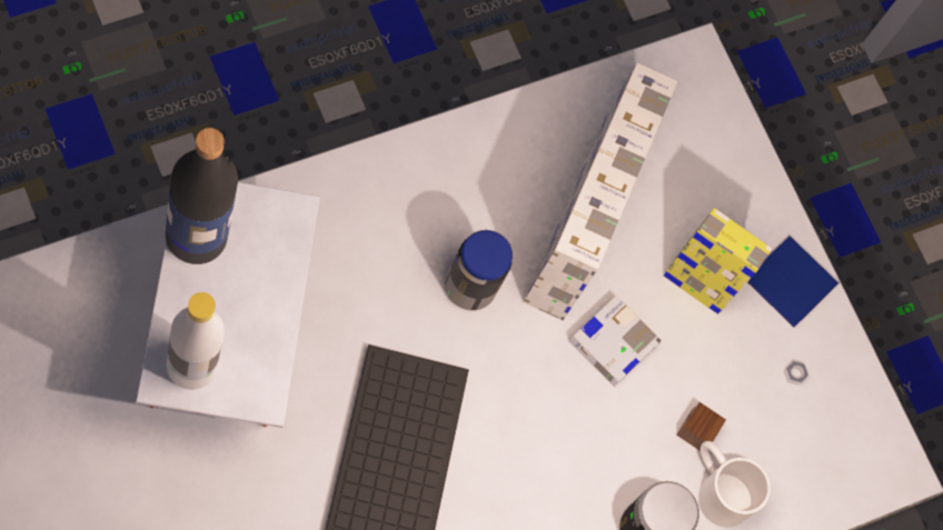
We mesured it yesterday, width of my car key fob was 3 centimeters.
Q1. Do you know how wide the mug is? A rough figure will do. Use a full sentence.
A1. The width across the mug works out to 8 centimeters.

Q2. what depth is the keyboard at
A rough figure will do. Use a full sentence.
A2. In camera coordinates, the keyboard has a depth of 264 centimeters.

